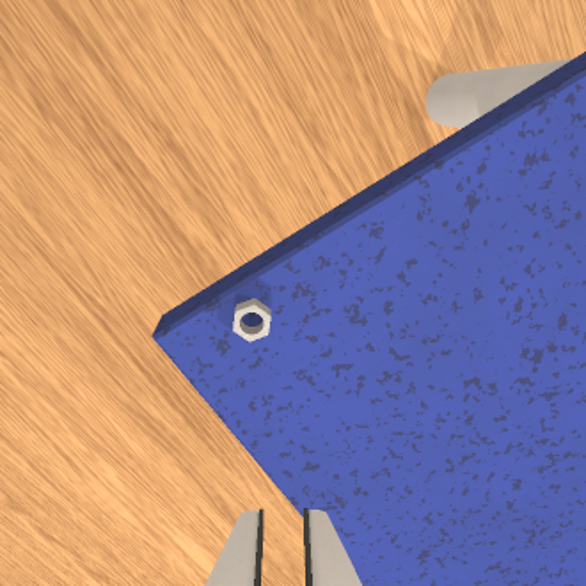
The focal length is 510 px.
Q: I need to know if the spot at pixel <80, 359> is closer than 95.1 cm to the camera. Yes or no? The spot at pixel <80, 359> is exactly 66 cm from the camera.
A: Yes.
